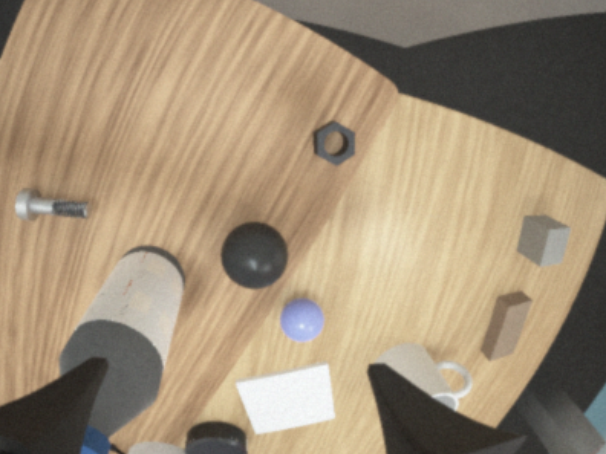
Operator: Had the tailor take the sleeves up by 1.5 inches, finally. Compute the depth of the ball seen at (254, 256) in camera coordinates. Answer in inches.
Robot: 10 inches
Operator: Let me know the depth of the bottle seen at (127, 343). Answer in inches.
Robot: 6.8 inches
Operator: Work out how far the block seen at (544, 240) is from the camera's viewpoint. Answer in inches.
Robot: 12.9 inches
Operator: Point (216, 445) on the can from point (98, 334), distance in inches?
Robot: 11.2 inches
